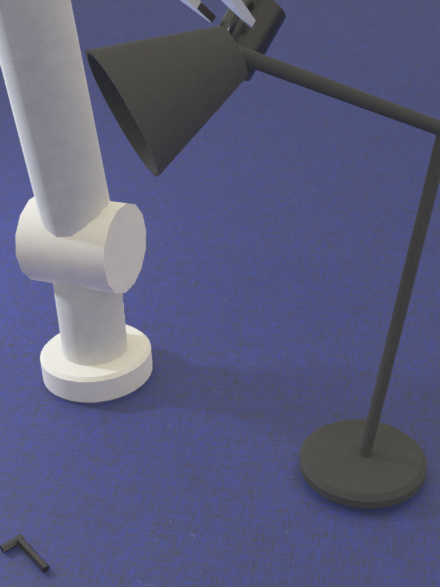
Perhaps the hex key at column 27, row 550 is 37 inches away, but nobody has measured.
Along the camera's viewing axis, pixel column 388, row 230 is 52.1 inches out.
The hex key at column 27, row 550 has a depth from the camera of 29 inches.
